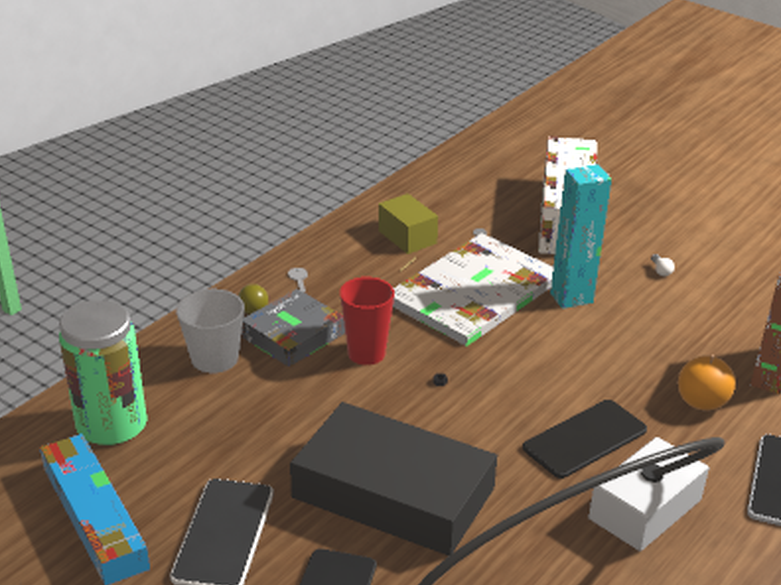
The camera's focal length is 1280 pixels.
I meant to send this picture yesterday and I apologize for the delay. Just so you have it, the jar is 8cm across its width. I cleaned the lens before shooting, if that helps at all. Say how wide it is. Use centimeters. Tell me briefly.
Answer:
The width of the jar is 8cm.
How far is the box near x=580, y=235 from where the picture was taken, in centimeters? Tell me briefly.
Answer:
The range from the camera to the box near x=580, y=235 is 166cm.
